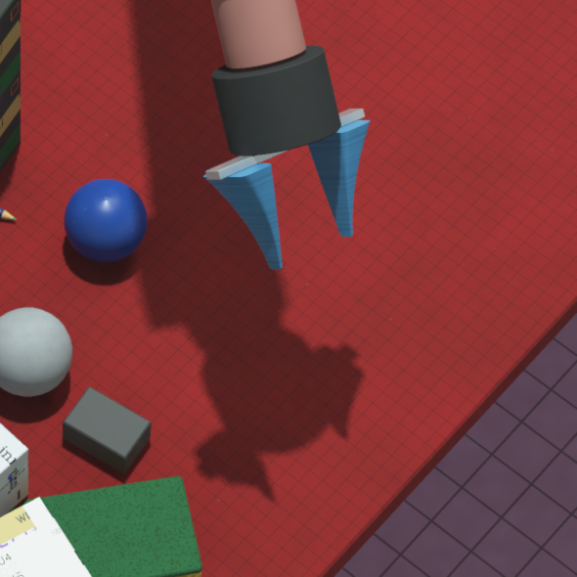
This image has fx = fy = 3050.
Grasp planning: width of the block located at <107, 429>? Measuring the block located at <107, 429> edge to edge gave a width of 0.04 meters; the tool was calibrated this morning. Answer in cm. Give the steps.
True size = 4.0 cm (as stated)
So the width is 4.0 cm.
